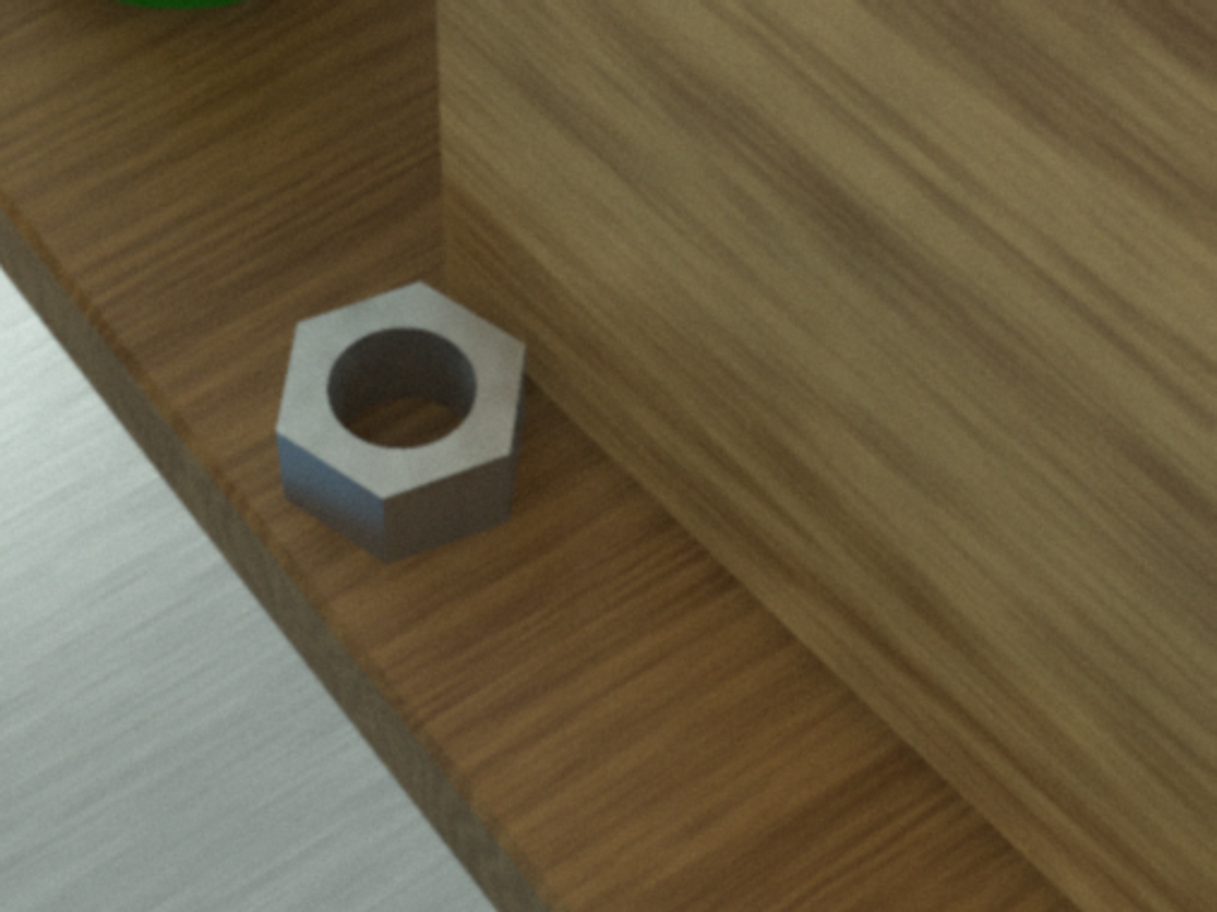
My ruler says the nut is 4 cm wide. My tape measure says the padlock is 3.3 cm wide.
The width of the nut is 4 cm.
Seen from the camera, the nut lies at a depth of 48.2 cm.
